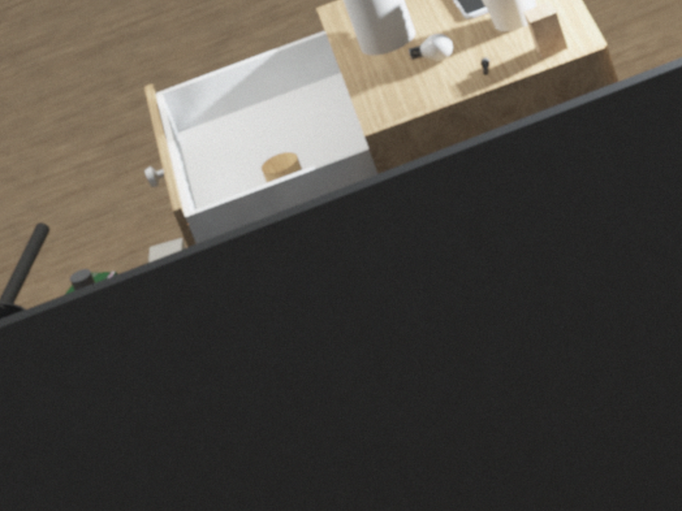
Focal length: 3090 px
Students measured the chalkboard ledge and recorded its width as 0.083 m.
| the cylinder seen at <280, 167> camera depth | 4 m. |
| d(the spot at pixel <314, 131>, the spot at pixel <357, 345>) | 0.5 m. |
